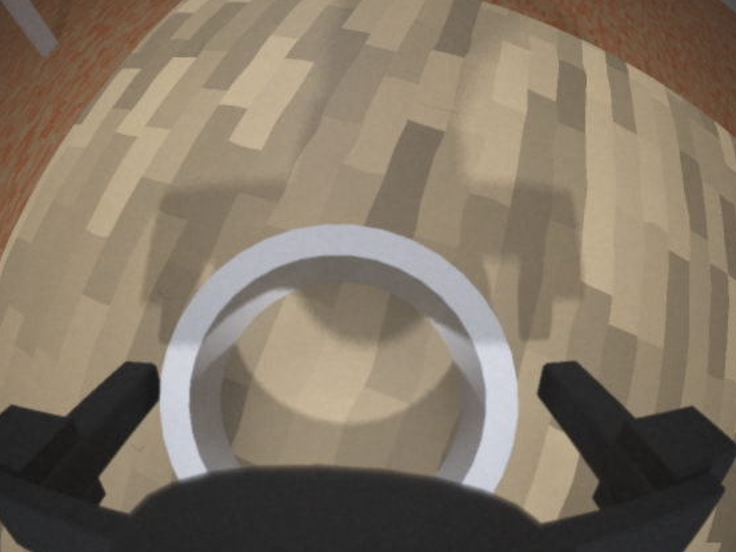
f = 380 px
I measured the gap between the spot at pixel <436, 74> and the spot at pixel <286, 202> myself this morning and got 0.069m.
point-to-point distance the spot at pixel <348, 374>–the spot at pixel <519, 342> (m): 0.043
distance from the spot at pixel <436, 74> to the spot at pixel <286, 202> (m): 0.069
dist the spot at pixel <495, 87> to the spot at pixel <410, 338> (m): 0.091
